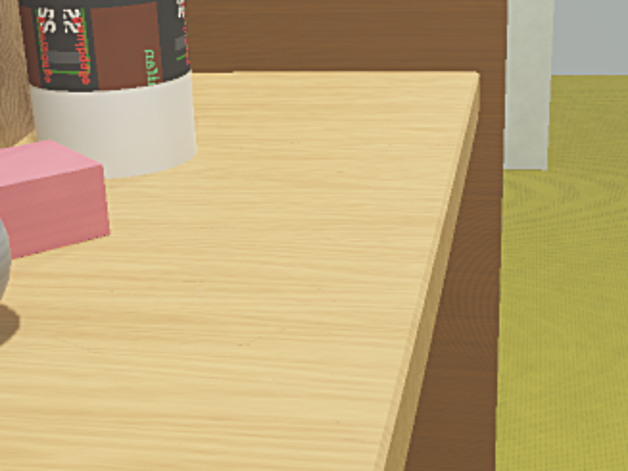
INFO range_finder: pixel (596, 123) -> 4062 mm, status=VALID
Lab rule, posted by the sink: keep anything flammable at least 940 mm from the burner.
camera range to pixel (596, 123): 4062 mm
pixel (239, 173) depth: 497 mm
